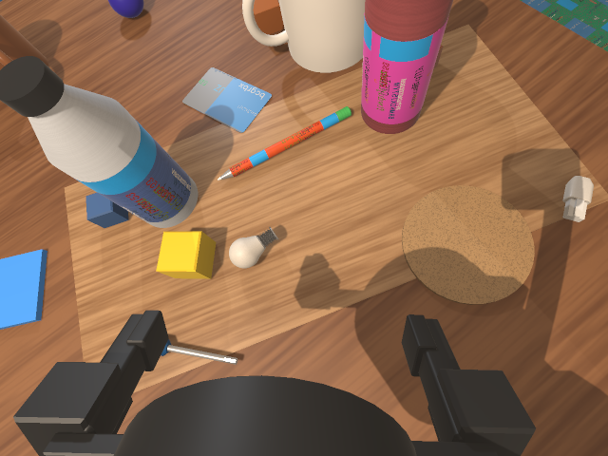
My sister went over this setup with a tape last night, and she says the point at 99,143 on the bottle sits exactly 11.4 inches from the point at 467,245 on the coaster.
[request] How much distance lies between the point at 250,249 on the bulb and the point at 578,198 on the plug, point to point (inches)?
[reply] 10.9 inches
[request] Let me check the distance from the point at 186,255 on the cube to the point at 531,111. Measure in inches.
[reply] 13.7 inches
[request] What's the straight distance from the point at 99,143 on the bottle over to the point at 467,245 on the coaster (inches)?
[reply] 11.4 inches
